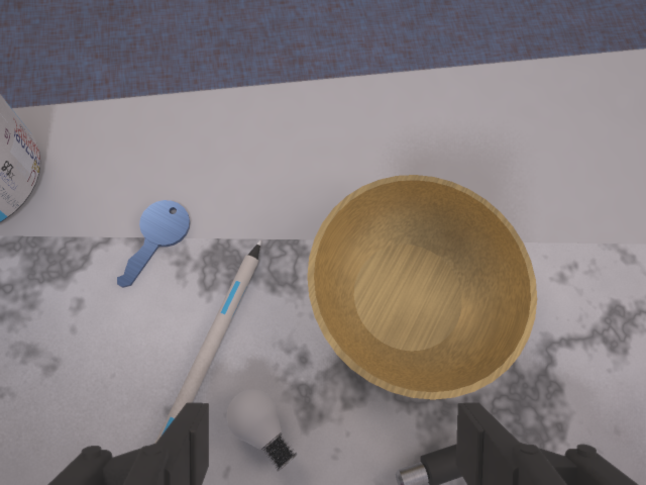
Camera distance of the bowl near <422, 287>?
27.6 cm
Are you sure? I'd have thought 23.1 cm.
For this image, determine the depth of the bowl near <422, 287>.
27.6 cm
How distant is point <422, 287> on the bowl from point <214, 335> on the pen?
10.8 cm
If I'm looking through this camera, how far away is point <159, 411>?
24.8 cm
